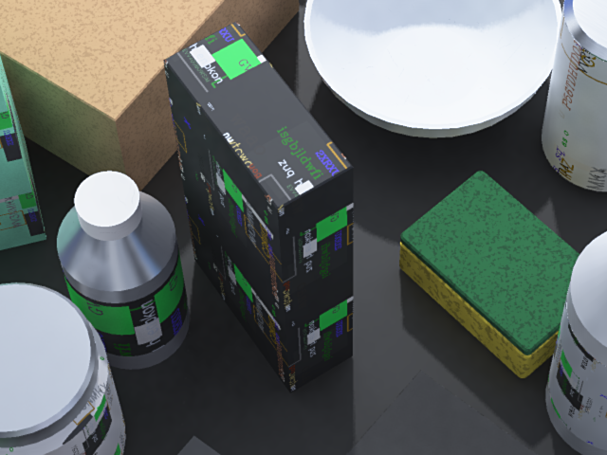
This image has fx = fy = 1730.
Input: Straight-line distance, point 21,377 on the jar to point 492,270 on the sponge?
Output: 24.6 centimetres
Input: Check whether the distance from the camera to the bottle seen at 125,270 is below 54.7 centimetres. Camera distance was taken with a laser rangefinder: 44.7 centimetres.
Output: yes
